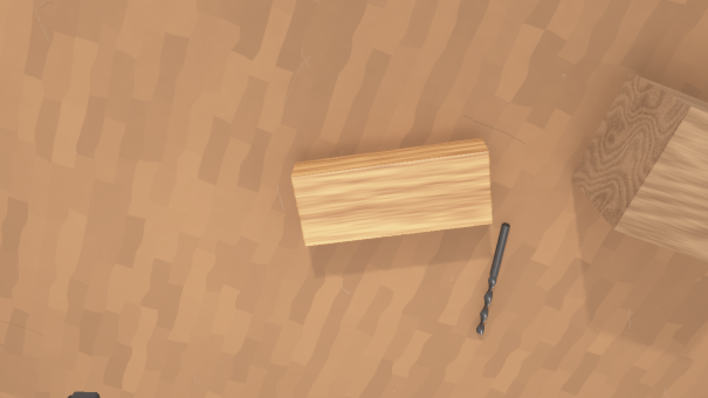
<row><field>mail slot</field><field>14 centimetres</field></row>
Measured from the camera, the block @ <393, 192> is 22.1 centimetres away.
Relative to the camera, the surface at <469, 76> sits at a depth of 21.8 centimetres.
